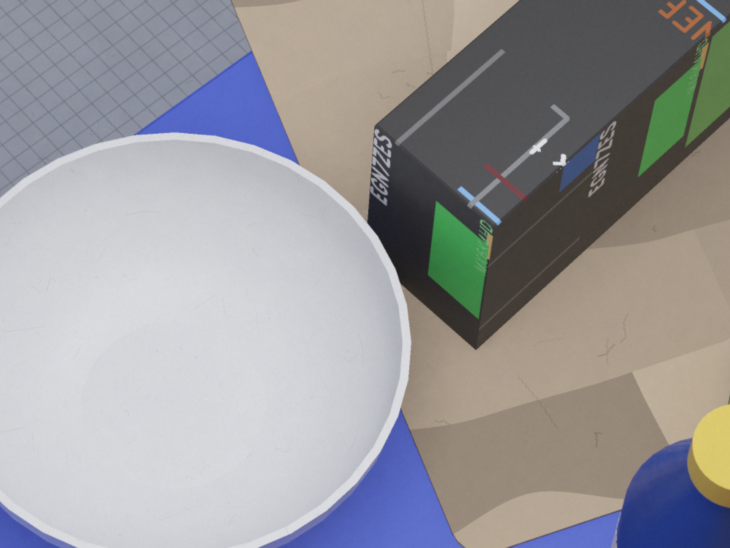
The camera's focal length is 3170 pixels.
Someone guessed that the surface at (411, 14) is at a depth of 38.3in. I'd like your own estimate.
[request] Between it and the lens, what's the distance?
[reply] 50.5in
